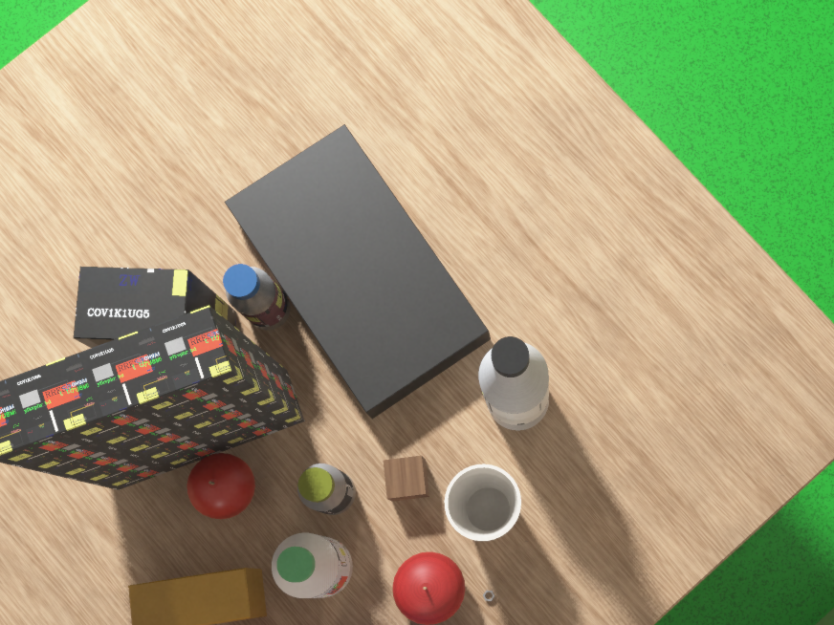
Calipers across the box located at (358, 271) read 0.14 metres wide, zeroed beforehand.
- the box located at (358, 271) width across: 0.14 metres
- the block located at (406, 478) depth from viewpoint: 1.192 metres
